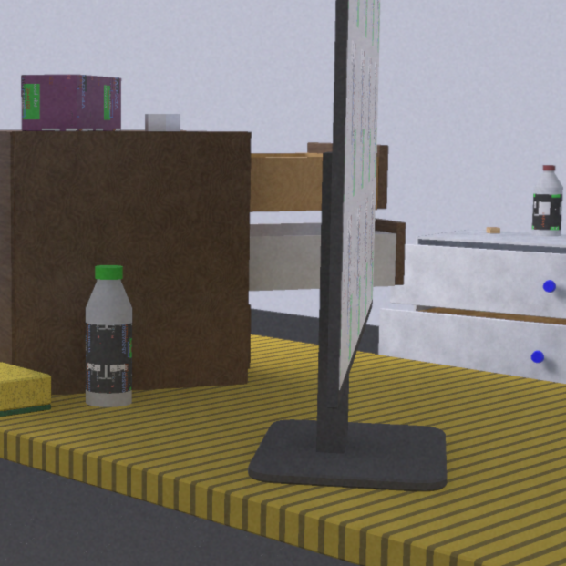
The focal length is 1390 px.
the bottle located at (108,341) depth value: 1.49 m
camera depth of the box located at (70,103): 1.58 m
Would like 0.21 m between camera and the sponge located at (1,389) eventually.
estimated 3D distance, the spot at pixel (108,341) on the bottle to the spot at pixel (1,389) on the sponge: 0.13 m
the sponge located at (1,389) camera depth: 1.44 m
